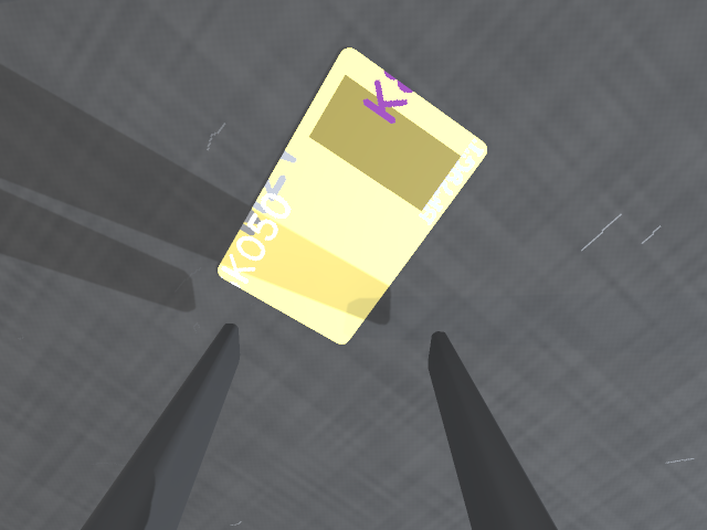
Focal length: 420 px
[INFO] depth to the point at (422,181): 135 mm
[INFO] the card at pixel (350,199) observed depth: 137 mm
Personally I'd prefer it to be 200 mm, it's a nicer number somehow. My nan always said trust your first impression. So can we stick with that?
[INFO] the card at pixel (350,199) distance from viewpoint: 137 mm
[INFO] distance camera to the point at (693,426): 168 mm
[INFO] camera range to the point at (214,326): 155 mm
